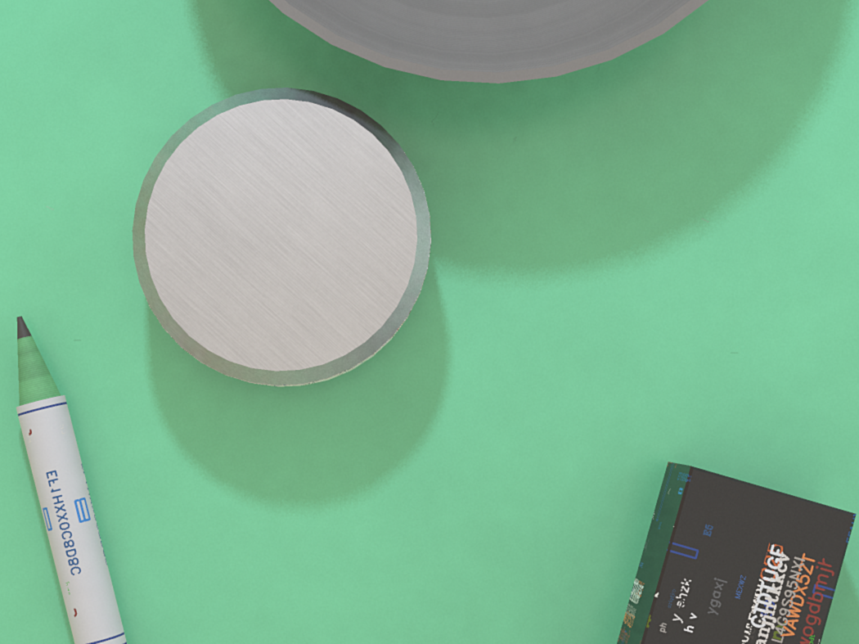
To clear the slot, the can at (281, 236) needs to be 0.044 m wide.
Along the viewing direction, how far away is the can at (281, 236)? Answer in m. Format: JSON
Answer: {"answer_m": 0.54}
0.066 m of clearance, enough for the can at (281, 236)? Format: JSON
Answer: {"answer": false}
